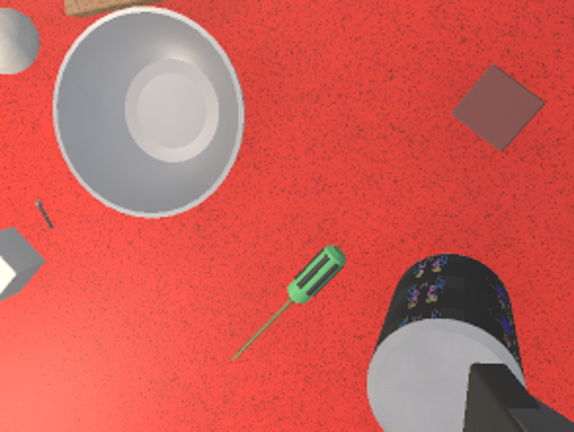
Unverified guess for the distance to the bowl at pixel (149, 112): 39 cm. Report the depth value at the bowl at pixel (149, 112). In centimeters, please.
44 cm
